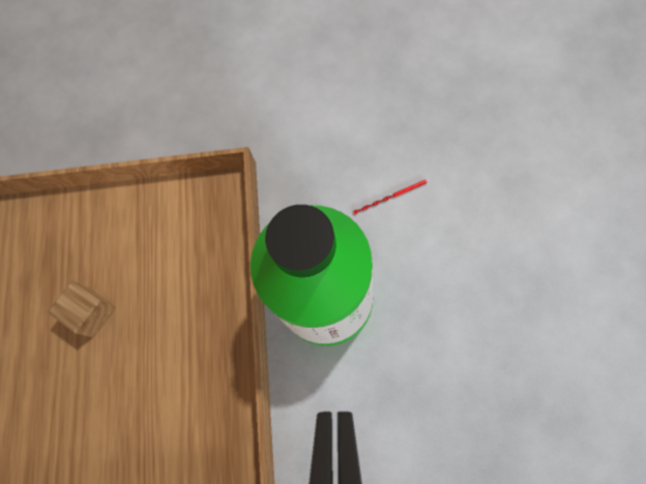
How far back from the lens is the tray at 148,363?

The range from the camera to the tray at 148,363 is 364 mm.

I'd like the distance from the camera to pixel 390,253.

Pixel 390,253 has a depth from the camera of 374 mm.

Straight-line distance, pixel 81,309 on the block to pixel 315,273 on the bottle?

Measured in 3D, the distance from pixel 81,309 on the block to pixel 315,273 on the bottle is 191 mm.

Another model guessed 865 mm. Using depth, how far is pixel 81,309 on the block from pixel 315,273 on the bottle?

Going straight from pixel 81,309 on the block to pixel 315,273 on the bottle covers 191 mm.

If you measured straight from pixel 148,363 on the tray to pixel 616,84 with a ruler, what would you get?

The segment joining pixel 148,363 on the tray and pixel 616,84 has a length of 388 mm.

